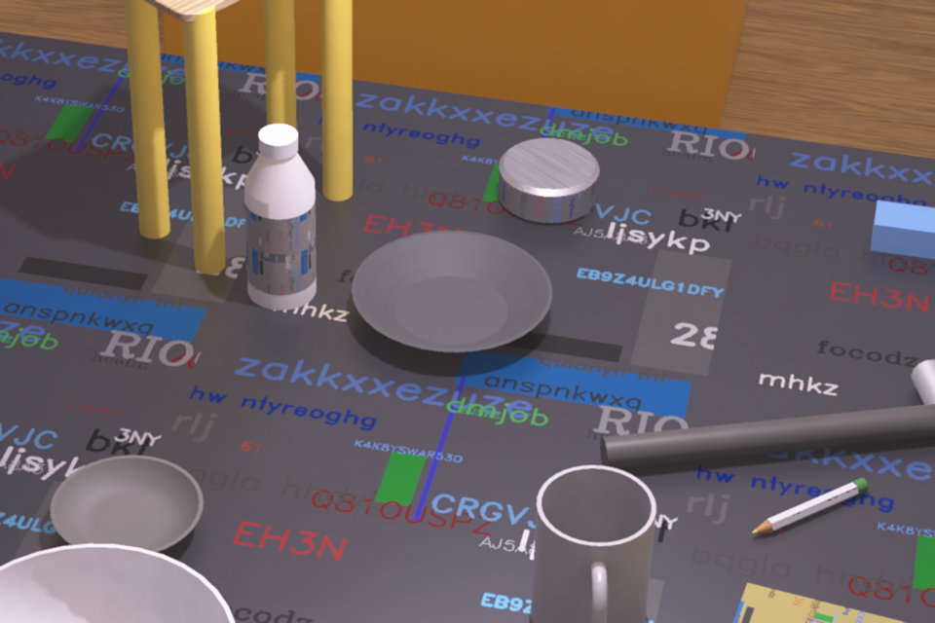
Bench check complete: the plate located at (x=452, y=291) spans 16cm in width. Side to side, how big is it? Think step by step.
True size: about 16.0 cm, as given
Answer: 16.0 cm
